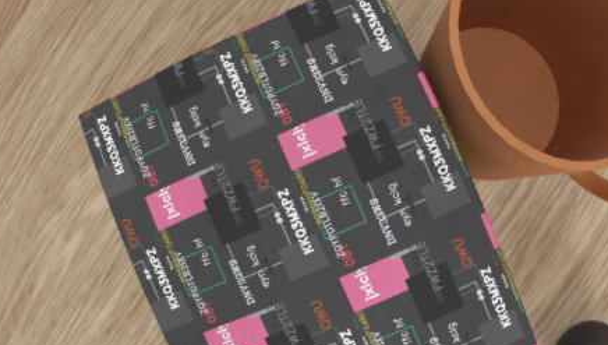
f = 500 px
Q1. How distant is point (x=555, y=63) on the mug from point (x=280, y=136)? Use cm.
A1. Around 16.4 cm

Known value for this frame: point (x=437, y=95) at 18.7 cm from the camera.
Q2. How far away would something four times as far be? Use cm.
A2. 74.8 cm

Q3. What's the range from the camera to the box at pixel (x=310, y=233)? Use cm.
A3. Around 17.2 cm

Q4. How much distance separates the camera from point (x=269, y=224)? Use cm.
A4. Around 17.3 cm

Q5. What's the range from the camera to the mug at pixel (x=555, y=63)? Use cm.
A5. Around 24.1 cm

